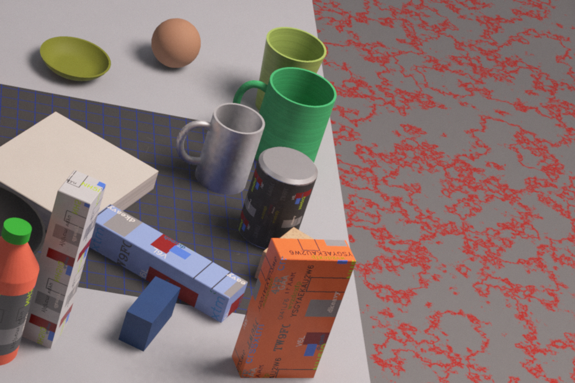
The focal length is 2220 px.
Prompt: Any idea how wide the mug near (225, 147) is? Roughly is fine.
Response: Approximately 0.1 m.

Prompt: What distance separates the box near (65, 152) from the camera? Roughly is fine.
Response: Approximately 2.7 m.

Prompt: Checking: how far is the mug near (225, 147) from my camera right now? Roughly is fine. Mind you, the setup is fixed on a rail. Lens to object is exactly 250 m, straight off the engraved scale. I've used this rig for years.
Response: About 2.8 m, going by the photo. Is 250 m a typo?

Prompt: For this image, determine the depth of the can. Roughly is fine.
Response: Approximately 2.7 m.

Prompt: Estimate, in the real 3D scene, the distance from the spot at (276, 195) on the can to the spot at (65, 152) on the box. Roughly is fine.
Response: Approximately 0.3 m.

